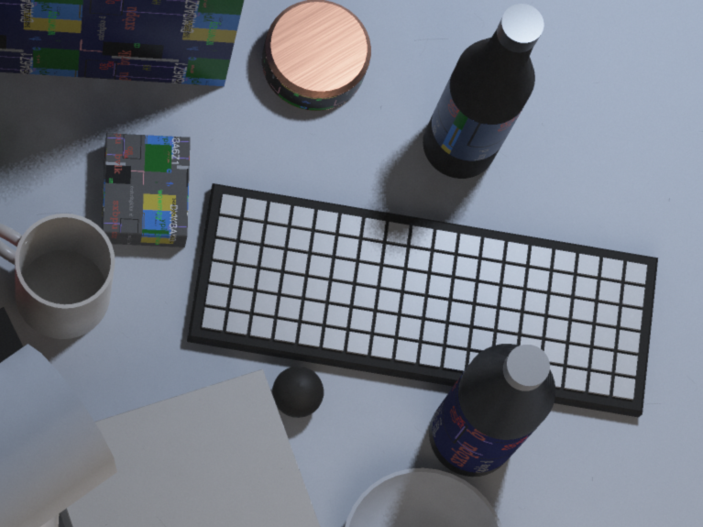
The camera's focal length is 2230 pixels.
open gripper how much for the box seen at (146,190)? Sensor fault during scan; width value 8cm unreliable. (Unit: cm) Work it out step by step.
Depth: about 174.6 cm
Endpoints: (104, 188), (188, 191)
Apparent size = sqrt((188 - 104)^2 + (191 - 188)^2) = 84 px
Actual size = depth * apparent size / focal length = 174.6 * 84 / 2230 = 6.6 cm
